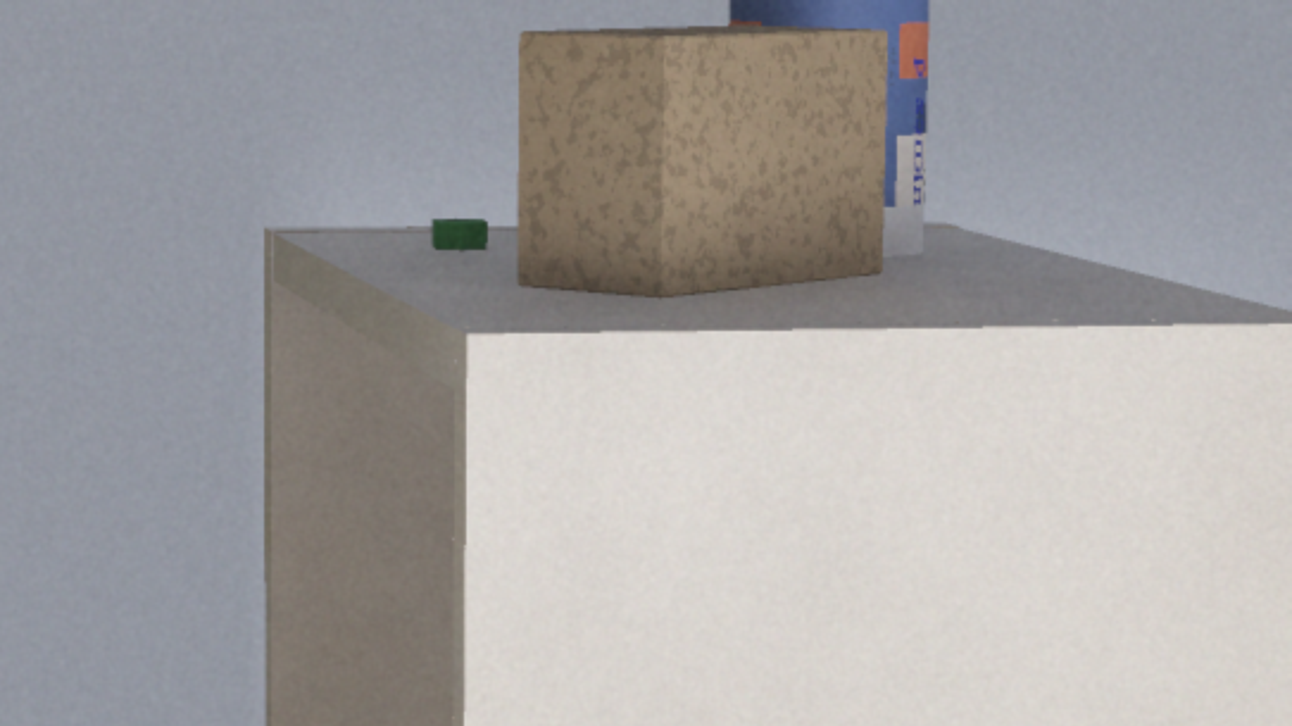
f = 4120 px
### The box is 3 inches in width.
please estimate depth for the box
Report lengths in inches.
around 46.9 inches

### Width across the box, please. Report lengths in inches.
3 inches

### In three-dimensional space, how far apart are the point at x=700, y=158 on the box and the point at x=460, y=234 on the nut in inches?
around 6.6 inches

